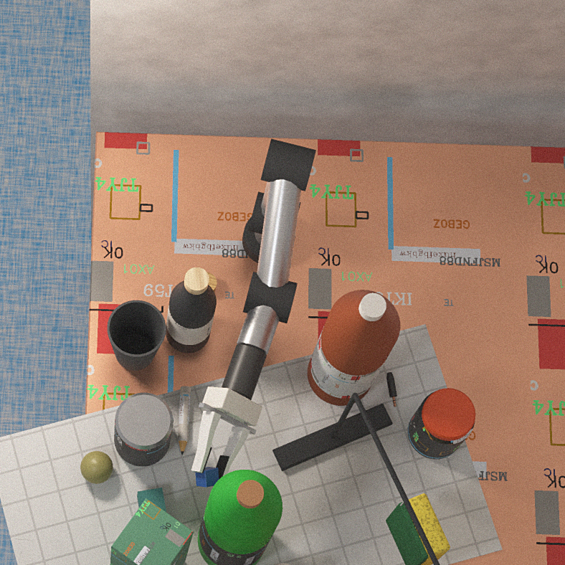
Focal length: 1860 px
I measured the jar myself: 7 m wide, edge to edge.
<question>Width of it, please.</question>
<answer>About 7 cm, going by the photo. Is 7 m a typo?</answer>
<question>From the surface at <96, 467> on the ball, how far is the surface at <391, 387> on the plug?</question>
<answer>around 41 cm</answer>
